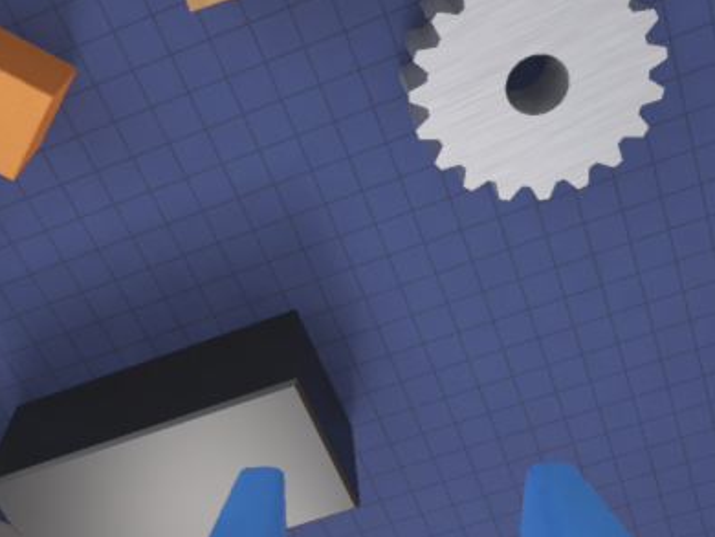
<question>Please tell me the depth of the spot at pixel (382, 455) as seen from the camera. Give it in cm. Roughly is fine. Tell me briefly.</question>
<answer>Roughly 24 cm.</answer>
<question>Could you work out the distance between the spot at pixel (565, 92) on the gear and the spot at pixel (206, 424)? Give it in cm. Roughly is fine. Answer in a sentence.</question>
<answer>I'd say 11 cm.</answer>
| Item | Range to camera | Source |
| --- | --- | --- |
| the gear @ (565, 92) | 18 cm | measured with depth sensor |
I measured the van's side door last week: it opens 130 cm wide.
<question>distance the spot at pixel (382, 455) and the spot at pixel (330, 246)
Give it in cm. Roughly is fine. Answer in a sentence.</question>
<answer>I get 7 cm.</answer>
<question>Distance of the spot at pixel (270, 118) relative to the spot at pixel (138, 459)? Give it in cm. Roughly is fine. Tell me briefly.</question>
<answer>9 cm</answer>
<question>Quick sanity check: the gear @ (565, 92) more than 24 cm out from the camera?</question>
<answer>No.</answer>
